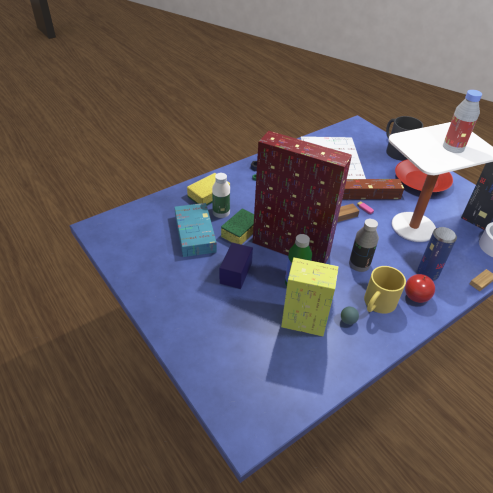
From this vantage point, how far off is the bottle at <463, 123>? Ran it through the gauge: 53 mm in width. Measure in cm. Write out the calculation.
Real span = 5.3 cm (as stated)
Edge pixels: (453, 116), (474, 125)
Apparent span = sqrt((474 - 453)**2 + (125 - 116)**2) = 23 px
Focal length ~ 480 px
Depth = focal length * real span / apparent span = 480 * 5.3 / 23 = 110.6 cm
